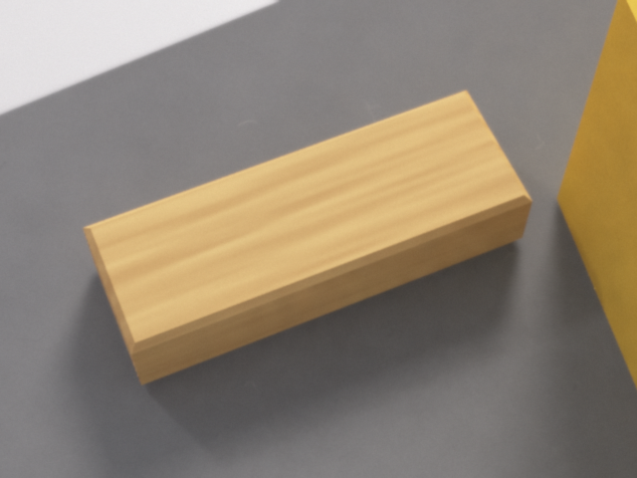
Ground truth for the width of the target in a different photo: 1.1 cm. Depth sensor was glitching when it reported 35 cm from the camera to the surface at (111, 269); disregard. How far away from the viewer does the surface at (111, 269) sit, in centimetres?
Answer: 27 cm.
